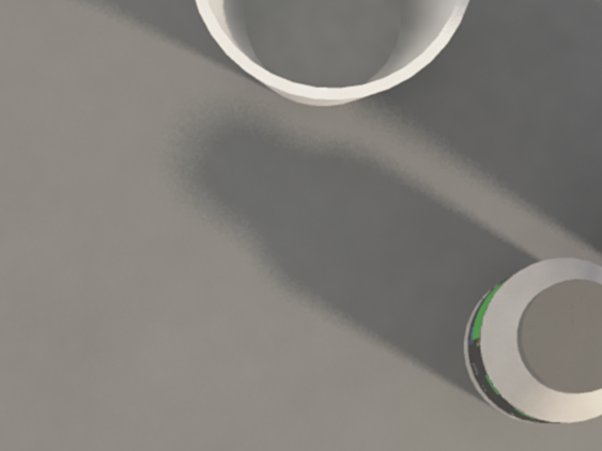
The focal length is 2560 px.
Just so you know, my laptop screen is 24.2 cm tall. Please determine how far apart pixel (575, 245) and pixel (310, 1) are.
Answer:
about 10.9 cm
